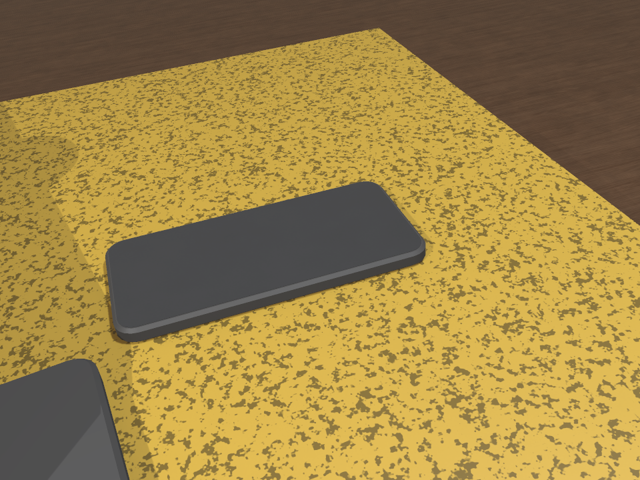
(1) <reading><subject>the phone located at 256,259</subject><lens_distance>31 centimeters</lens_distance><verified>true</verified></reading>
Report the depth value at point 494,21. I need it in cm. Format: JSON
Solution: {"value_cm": 241.2}
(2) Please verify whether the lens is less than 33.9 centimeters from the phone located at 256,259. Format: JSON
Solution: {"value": true}
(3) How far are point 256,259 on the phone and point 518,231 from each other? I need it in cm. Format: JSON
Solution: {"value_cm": 12.8}
